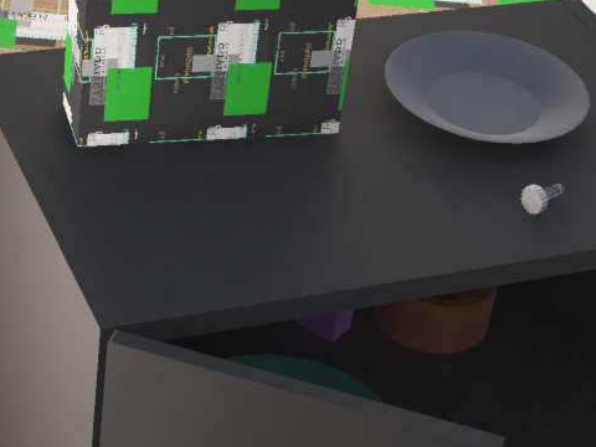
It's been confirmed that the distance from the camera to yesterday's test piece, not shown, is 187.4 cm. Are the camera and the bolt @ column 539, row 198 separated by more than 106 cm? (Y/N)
Y

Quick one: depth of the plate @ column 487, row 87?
140.8 cm

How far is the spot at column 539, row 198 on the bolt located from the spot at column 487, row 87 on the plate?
15.4 cm

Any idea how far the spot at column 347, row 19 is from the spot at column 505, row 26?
24.2 cm

